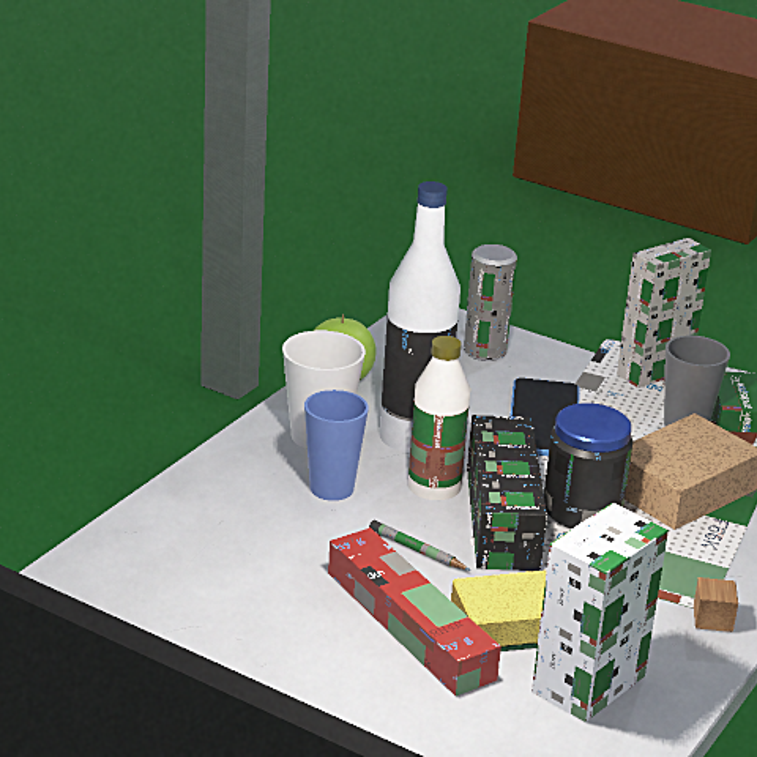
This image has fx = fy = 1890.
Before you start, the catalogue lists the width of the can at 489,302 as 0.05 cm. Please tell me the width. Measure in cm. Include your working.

0.05 cm can't be right, so I'll go by the picture.
Depth ≈ 223.3 cm
Opposite edges: (468, 300), (511, 304)
Span in pixels = √((511 - 468)² + (304 - 300)²) = 43 px
Actual span = depth × span in pixels / focal length = 223.3 × 43 / 1890 = 5.1 cm
